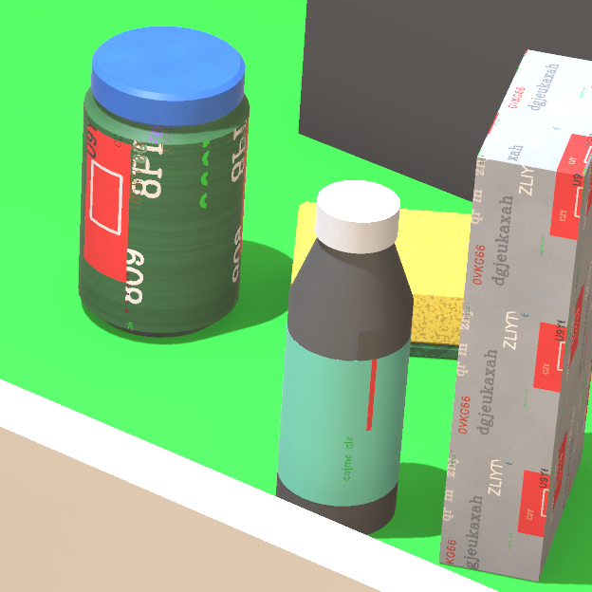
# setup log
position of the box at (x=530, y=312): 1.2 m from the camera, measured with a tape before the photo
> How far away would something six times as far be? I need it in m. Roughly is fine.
7.2 m.
